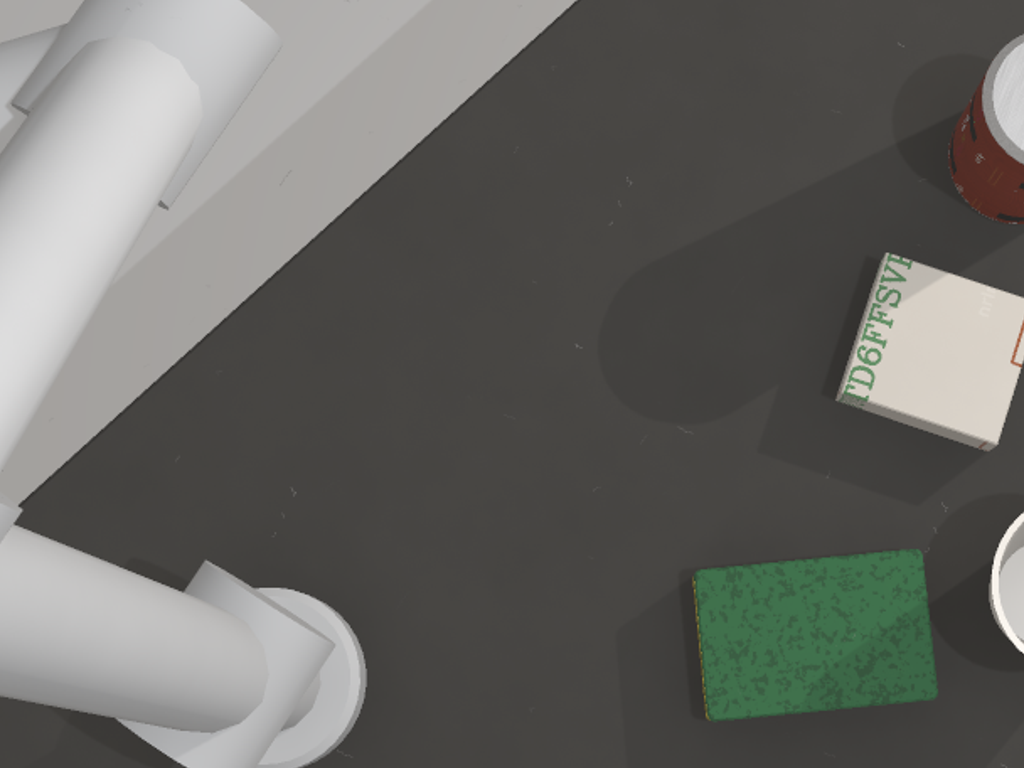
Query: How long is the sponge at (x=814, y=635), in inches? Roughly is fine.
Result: About 4 in, I think.
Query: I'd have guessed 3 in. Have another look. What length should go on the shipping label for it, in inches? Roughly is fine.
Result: Maybe 4 in.
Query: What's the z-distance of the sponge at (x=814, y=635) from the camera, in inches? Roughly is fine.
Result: Maybe 44 in.
